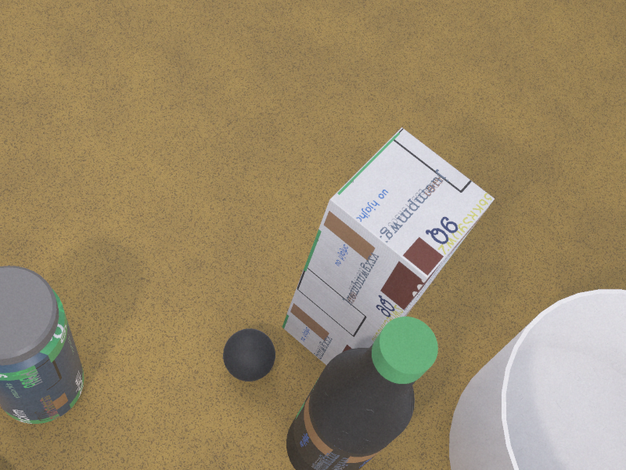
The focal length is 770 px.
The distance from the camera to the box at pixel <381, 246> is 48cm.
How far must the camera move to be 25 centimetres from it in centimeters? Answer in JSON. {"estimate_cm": 23}
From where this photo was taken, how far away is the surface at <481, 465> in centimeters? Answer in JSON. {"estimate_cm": 58.6}
